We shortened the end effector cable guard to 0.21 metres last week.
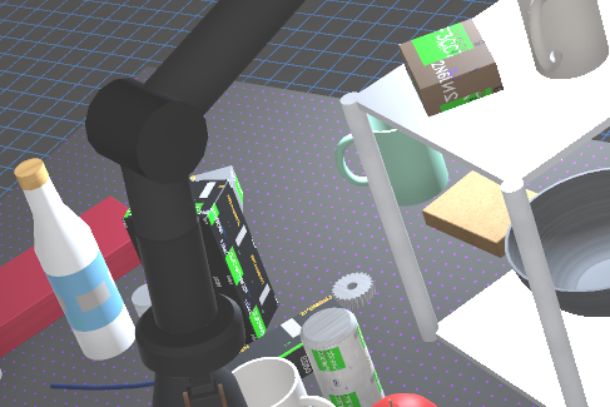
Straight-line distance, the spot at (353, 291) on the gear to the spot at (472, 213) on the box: 0.15 metres.
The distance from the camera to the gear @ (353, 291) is 2.02 metres.
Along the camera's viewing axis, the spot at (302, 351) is 1.94 metres out.
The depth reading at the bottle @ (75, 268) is 2.01 metres.
